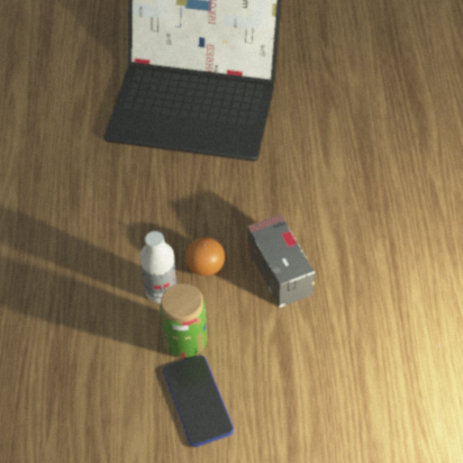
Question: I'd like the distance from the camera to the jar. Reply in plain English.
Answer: 174 cm or so.

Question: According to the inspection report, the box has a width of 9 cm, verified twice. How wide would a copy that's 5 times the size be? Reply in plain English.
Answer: It works out to 45 cm.

